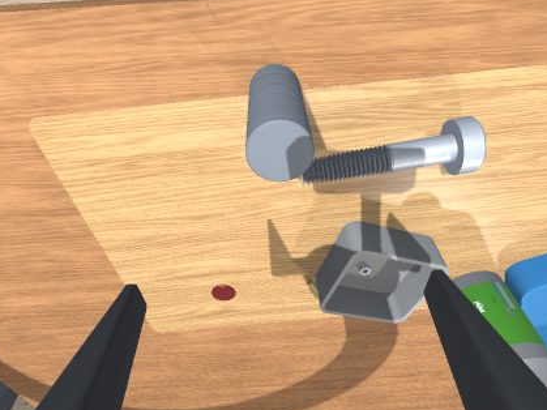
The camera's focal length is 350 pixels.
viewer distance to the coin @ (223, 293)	35.6 centimeters
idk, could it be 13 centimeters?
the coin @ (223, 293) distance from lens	35.6 centimeters
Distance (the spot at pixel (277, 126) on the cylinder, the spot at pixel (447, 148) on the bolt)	13.3 centimeters
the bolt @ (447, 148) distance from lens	22.9 centimeters
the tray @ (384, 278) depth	34.7 centimeters
